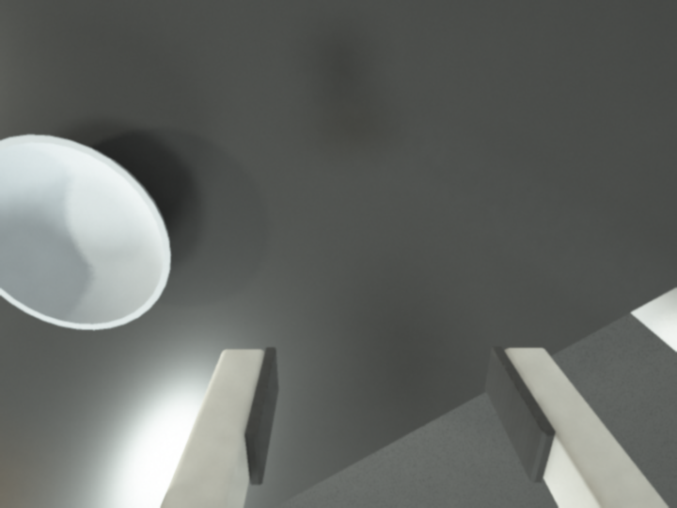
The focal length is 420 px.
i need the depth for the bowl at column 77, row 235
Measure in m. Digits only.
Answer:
0.208
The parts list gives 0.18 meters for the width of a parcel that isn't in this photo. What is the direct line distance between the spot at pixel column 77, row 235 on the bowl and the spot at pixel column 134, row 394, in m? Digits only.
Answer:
0.107
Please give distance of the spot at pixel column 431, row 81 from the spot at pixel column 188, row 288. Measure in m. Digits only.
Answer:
0.16
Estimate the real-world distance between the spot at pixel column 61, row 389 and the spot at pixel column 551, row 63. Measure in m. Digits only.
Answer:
0.318
